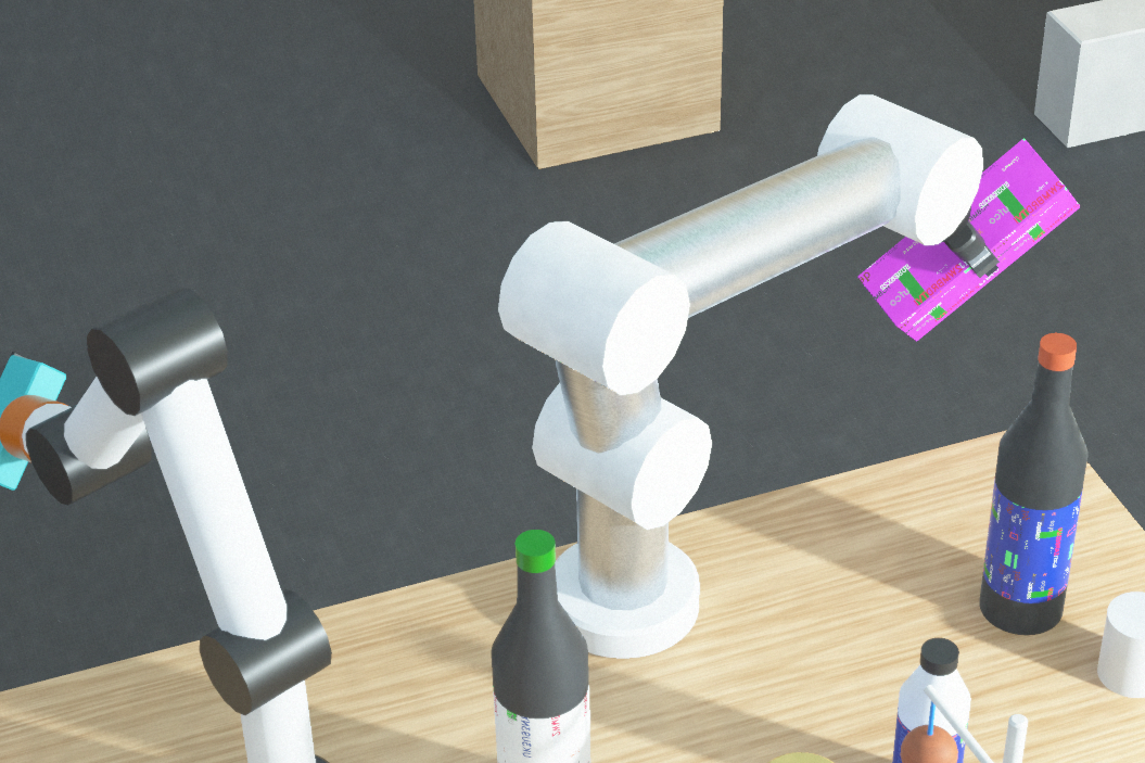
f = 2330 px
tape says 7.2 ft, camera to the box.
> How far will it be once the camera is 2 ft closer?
5.2 ft.
